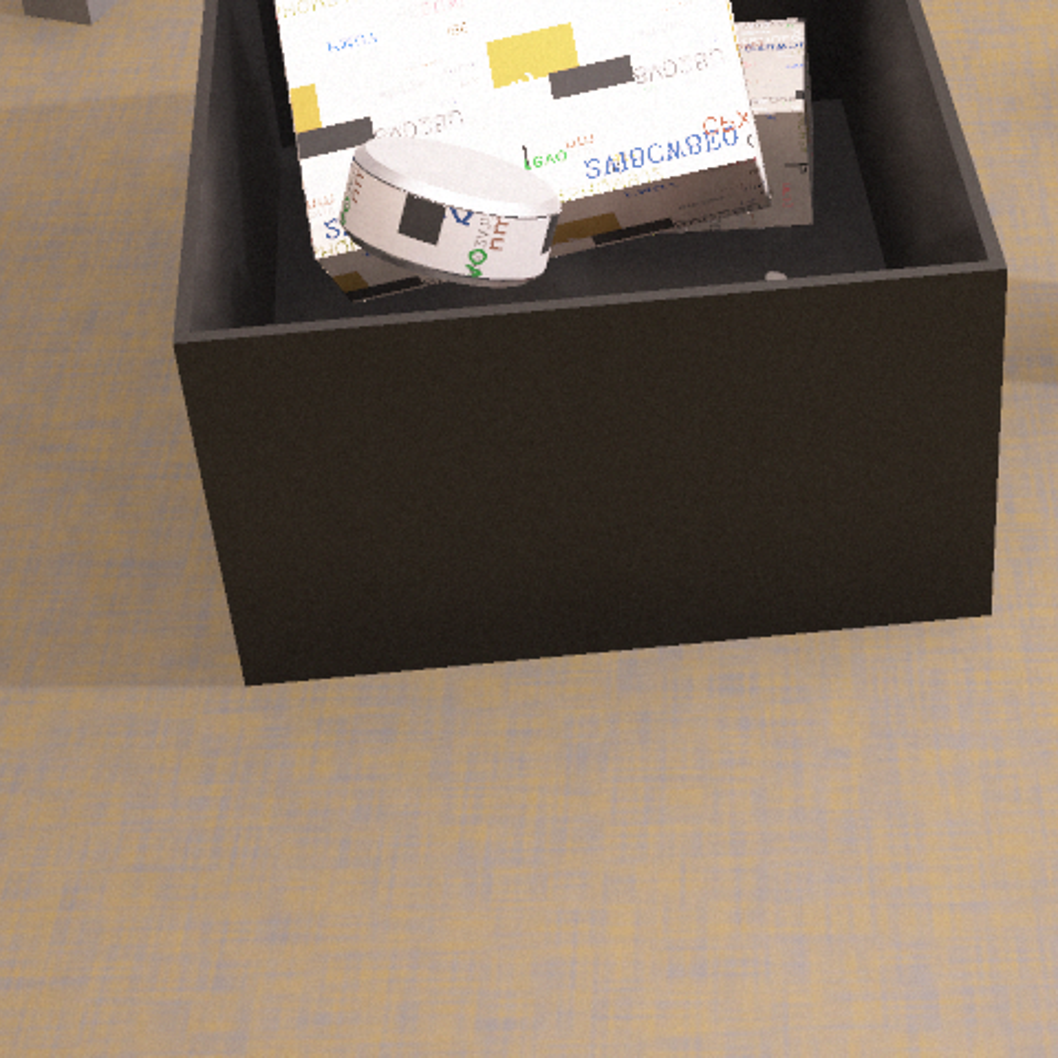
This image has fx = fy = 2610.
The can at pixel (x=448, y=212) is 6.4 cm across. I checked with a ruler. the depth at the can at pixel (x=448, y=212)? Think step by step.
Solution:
Physical size ~ 6.4 cm, as given
Edge pixels: (347, 186), (552, 238)
Size in the image = sqrt((552 - 347)**2 + (238 - 186)**2) = 211 px
Distance from the camera = focal length * physical size / size in the image = 2610 * 6.4 / 211 = 79.2 cm
